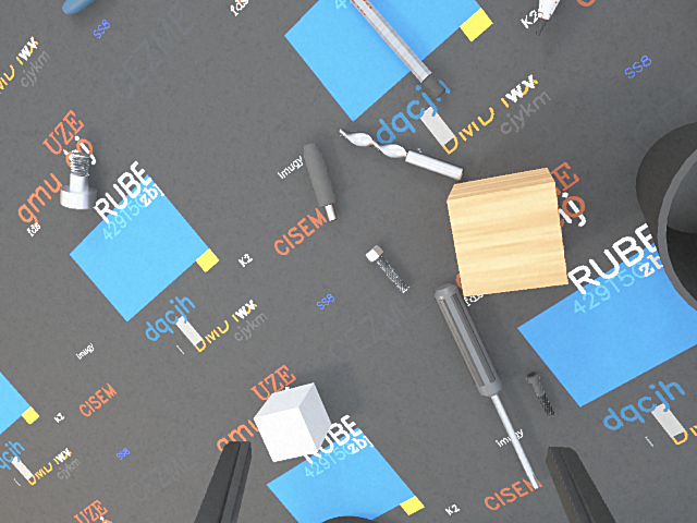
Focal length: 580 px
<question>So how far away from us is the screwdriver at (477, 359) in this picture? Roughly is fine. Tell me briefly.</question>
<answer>The screwdriver at (477, 359) sits 14 in from the camera.</answer>
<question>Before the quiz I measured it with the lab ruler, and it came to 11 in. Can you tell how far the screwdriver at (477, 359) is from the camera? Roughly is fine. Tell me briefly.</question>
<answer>The screwdriver at (477, 359) is at a depth of 11 in.</answer>
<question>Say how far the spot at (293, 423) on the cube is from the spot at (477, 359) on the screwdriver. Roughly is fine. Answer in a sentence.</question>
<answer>Measured in 3D, the distance from the spot at (293, 423) on the cube to the spot at (477, 359) on the screwdriver is 4 in.</answer>
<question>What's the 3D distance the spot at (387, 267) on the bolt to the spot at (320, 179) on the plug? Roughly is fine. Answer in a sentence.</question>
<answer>A string stretched from the spot at (387, 267) on the bolt to the spot at (320, 179) on the plug would measure 2 in.</answer>
